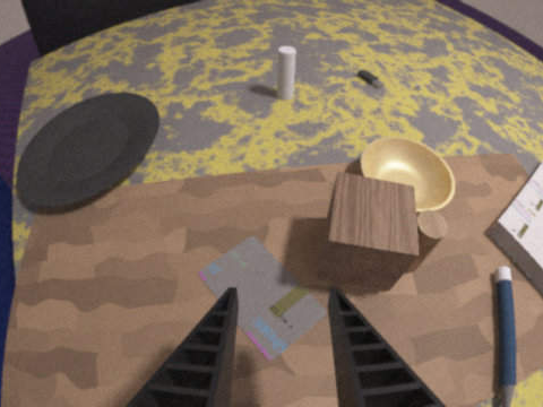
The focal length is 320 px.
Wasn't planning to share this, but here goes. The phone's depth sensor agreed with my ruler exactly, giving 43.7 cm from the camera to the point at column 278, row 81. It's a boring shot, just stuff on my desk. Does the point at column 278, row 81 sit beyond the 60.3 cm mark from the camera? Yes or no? No
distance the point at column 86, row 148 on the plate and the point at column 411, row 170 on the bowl 43.4 cm
